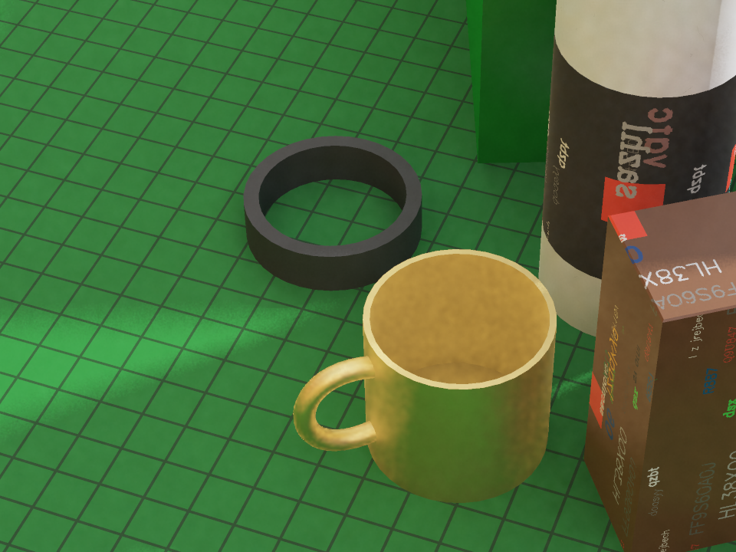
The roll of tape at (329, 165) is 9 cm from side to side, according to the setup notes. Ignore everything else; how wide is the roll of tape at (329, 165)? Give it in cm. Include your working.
Physical span ≈ 9.0 cm (given)
No estimate is needed, so the answer is 9.0 cm.
